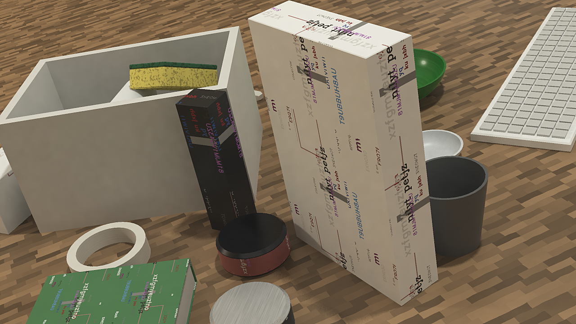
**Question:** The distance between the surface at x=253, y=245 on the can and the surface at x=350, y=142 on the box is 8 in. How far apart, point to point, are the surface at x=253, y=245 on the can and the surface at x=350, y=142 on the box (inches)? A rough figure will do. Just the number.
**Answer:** 8

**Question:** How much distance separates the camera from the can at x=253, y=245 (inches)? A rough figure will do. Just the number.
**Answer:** 34

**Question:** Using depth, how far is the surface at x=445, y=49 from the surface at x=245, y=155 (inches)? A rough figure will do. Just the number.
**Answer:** 19

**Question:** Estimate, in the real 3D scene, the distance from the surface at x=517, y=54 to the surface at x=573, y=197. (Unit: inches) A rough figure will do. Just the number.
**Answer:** 16

